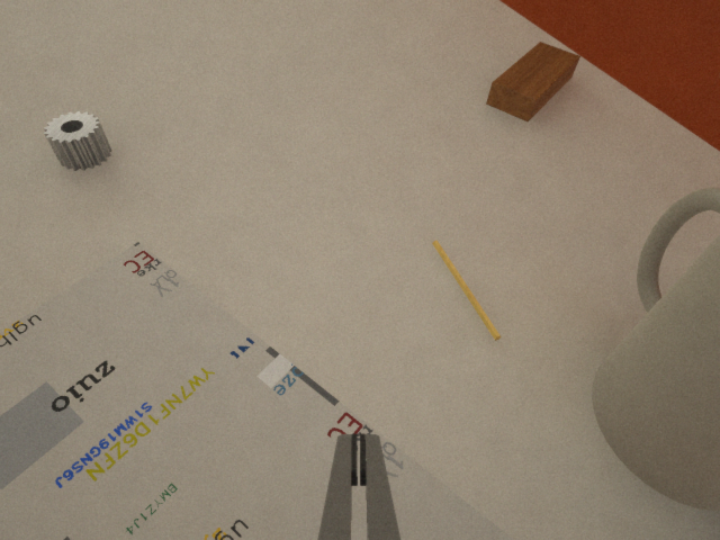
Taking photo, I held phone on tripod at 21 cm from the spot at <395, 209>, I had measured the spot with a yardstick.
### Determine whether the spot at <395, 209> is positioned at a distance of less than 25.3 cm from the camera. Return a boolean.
true

